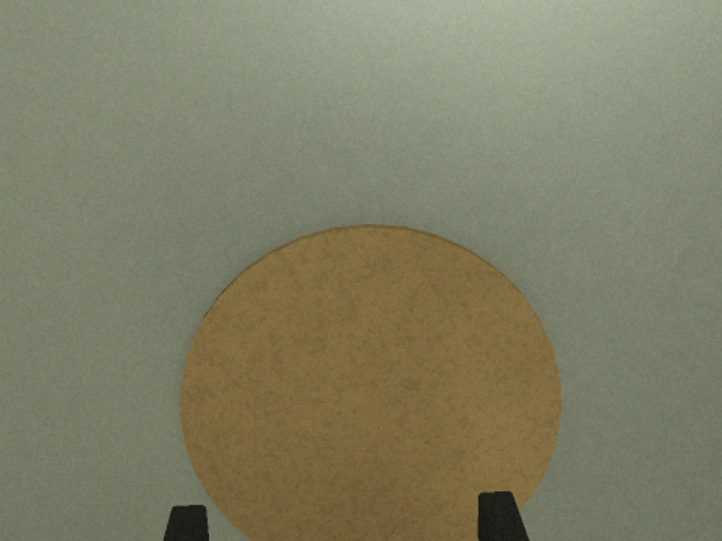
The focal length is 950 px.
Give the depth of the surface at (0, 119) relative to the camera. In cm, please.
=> About 23.1 centimeters.
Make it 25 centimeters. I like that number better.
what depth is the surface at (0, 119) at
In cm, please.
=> Depth: 23.1 centimeters.
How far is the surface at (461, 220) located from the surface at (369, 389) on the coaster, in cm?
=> Around 5 centimeters.
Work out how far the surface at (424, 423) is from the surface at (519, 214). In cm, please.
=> approx 6 centimeters
